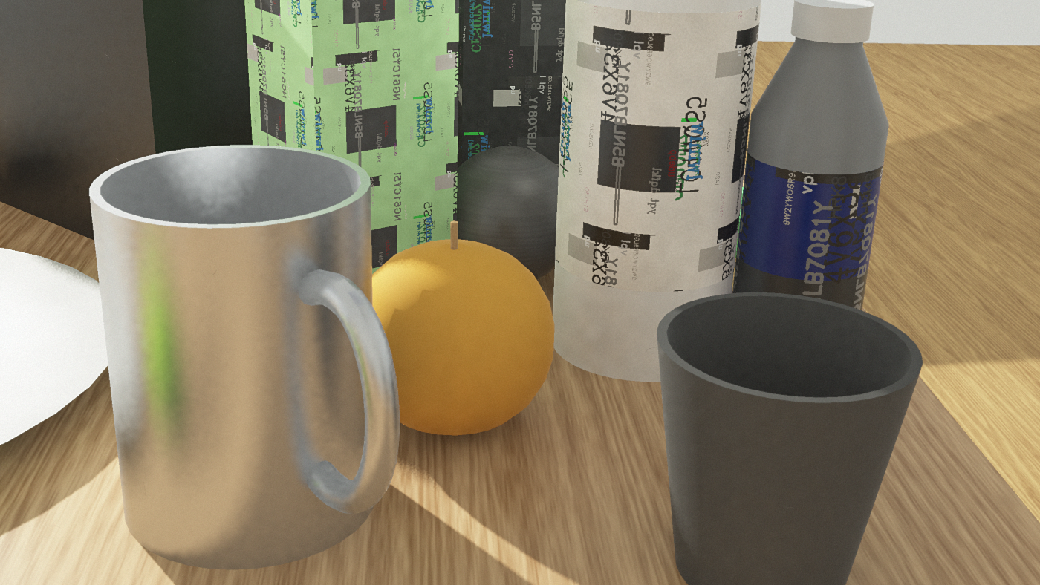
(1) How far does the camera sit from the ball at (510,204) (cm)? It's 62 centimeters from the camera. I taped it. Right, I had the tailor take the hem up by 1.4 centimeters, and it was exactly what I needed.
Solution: 62 centimetres
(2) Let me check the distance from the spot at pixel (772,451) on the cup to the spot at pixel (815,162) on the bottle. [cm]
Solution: 19.1 centimetres
